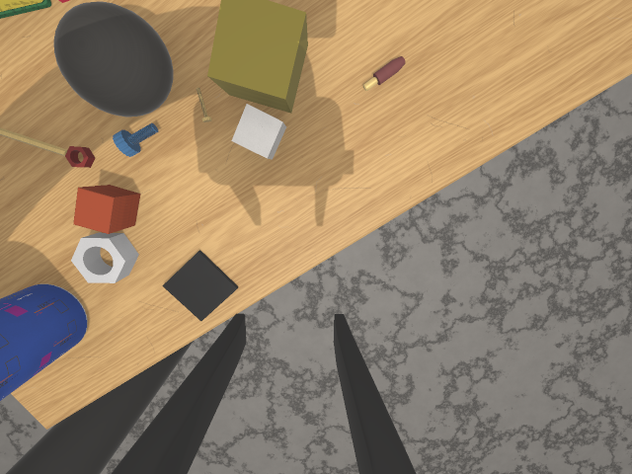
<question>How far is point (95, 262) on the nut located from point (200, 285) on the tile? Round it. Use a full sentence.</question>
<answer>Going straight from point (95, 262) on the nut to point (200, 285) on the tile covers 9 centimetres.</answer>
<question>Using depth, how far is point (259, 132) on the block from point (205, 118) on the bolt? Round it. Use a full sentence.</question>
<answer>The 3D distance between point (259, 132) on the block and point (205, 118) on the bolt comes to 5 centimetres.</answer>
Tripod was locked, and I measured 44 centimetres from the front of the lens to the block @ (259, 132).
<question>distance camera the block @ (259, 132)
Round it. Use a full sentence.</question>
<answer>The range from the camera to the block @ (259, 132) is 44 centimetres.</answer>
